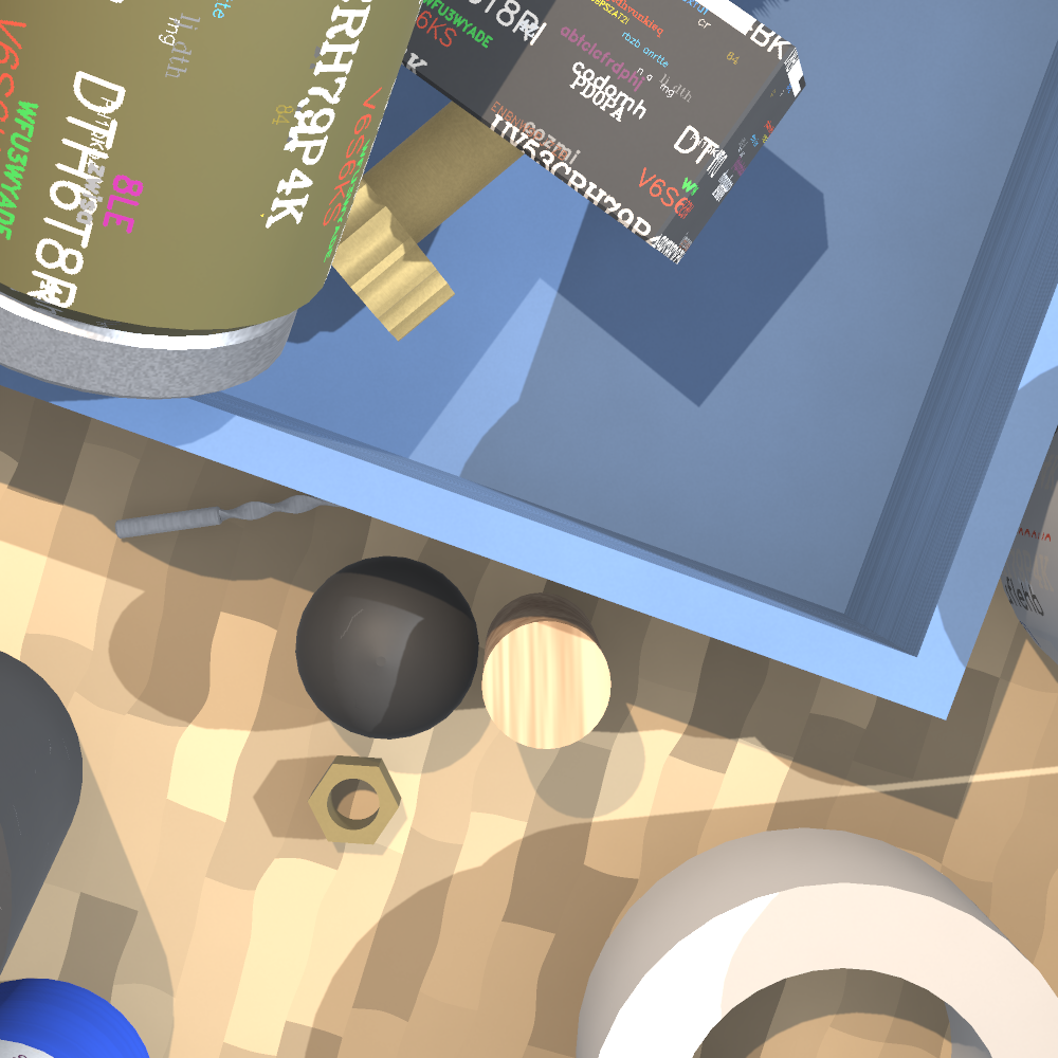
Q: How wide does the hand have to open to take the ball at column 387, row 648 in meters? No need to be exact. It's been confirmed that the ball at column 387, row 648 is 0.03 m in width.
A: 0.03 m
